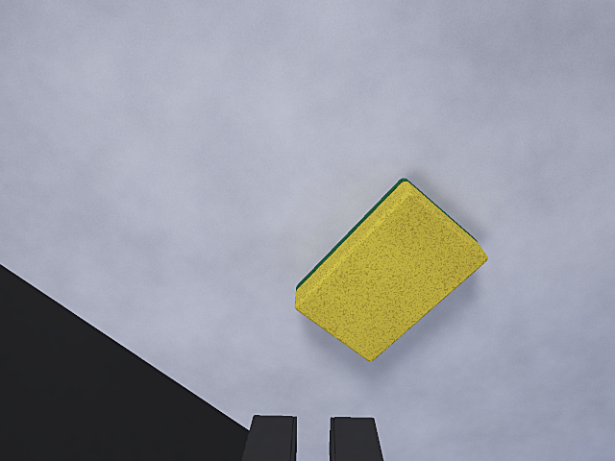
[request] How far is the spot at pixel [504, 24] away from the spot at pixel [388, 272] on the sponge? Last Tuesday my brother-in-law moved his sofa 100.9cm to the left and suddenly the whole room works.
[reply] approx. 15.7cm
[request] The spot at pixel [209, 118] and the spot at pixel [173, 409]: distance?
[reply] approx. 153.1cm
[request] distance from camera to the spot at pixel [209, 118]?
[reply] approx. 28.7cm
